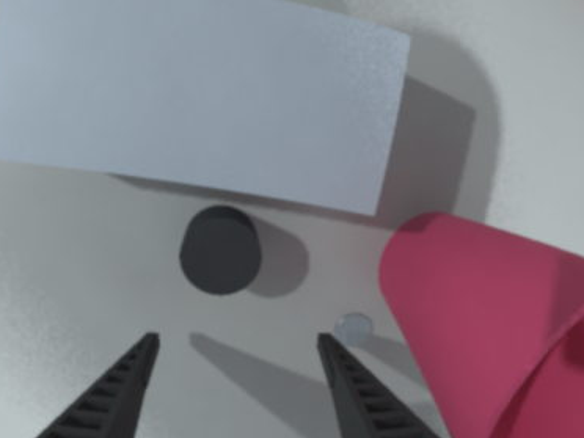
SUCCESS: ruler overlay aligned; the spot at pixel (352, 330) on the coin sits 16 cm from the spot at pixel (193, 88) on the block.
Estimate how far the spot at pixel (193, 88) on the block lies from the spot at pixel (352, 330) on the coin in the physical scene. 16 cm.
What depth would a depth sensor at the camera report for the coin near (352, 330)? 22.4 cm.
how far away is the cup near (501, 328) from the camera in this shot 10.5 cm.
